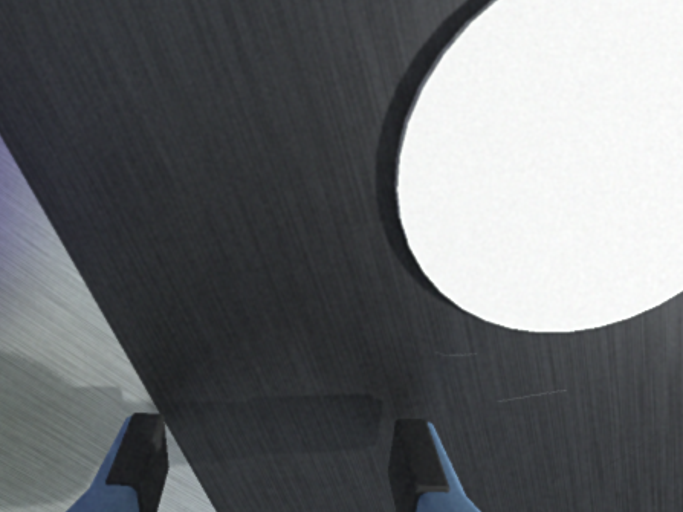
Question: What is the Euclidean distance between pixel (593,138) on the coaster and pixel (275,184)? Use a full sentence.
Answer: A string stretched from pixel (593,138) on the coaster to pixel (275,184) would measure 2.8 inches.

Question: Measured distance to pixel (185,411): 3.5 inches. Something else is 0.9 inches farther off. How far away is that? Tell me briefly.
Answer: That would be 4.4 inches.

